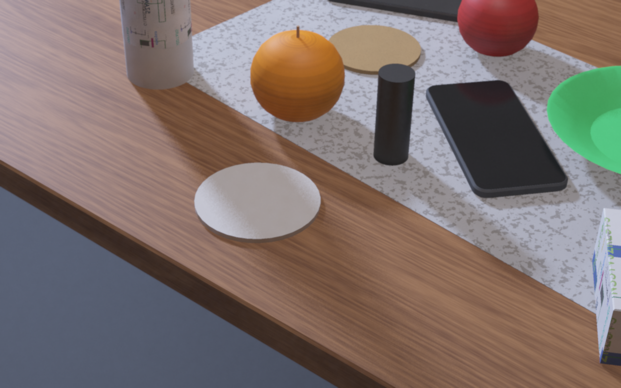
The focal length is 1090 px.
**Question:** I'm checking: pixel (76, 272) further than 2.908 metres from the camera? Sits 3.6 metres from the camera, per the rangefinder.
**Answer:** yes

